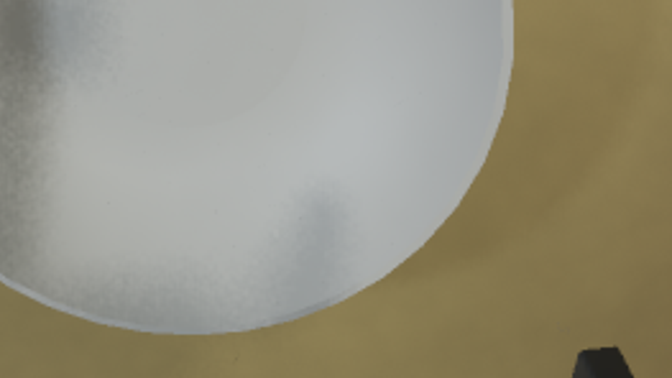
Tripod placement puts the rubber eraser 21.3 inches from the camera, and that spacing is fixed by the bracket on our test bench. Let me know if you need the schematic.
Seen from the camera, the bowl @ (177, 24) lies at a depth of 9.7 inches.
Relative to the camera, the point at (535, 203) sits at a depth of 11.6 inches.
